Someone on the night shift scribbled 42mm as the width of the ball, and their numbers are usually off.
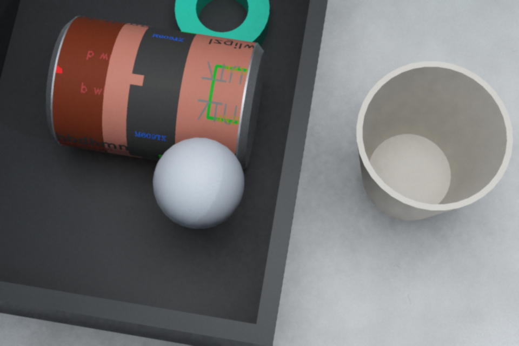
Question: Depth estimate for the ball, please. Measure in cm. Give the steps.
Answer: True span ≈ 4.6 cm
Endpoints: (153, 183), (244, 183)
Span in the image = 244 − 153 = 91 px
Focal length ≈ 870 px
Depth = focal length × true span / span in the image = 870 × 4.6 / 91 = 44.0 cm
